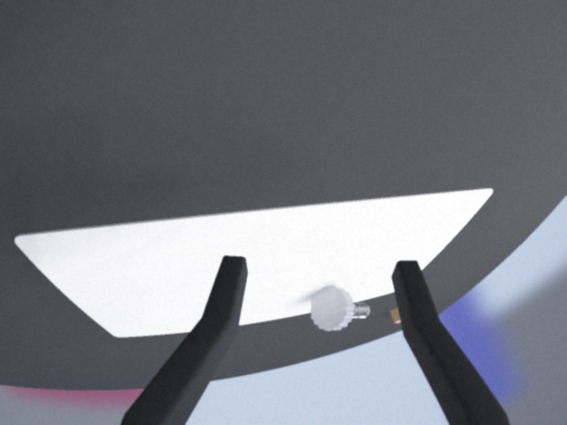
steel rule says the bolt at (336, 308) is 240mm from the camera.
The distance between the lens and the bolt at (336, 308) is 240mm.
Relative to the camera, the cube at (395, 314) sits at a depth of 424mm.
